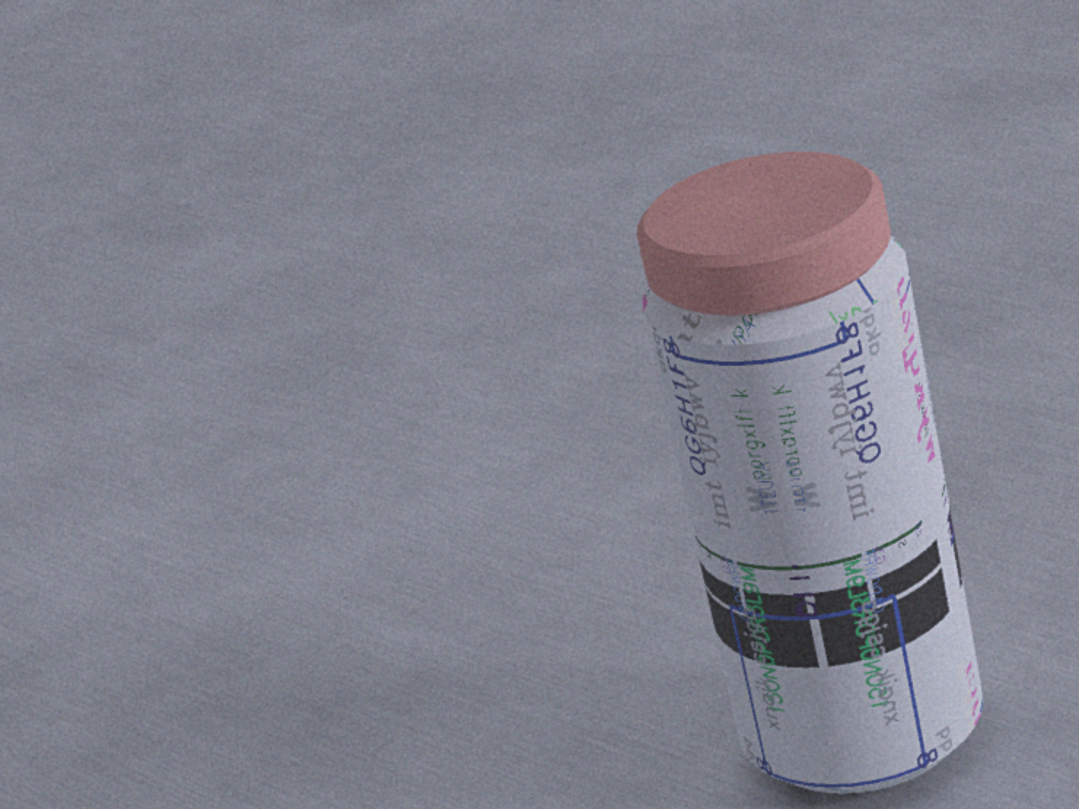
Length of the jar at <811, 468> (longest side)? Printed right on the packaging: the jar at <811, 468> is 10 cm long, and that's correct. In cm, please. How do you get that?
Actual size: about 10.0 cm (as stated)
There's nothing to calculate: the length is 10.0 cm.
